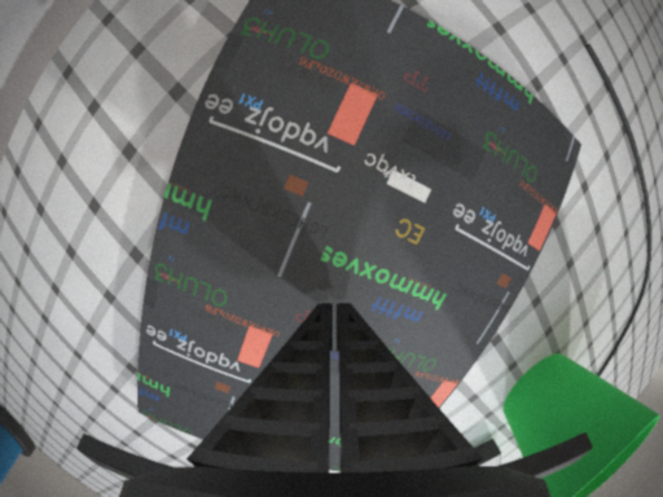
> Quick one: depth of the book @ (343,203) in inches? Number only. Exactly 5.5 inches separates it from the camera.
5.5
